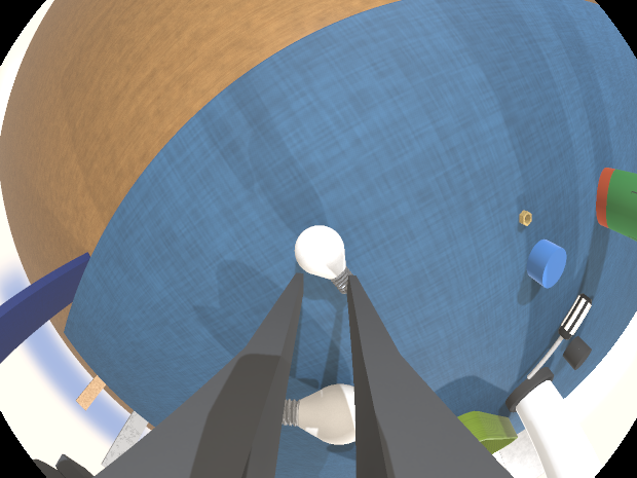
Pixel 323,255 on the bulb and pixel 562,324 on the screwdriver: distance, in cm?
Around 30.7 centimeters.
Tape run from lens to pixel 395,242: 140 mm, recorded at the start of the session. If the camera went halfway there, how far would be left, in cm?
That comes to 7 centimeters.
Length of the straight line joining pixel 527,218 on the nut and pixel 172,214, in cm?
27.4 centimeters
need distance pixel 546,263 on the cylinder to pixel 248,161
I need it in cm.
It comes to 23.6 centimeters.
